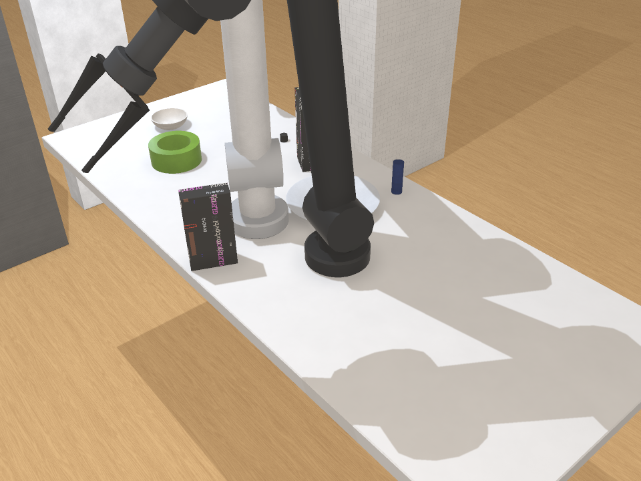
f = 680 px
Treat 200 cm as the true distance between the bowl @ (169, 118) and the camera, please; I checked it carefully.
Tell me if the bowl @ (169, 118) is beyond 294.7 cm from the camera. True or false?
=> false
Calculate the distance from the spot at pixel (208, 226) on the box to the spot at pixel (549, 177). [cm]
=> 249 cm
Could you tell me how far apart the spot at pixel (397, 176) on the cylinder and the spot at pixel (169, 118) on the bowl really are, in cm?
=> 75.4 cm
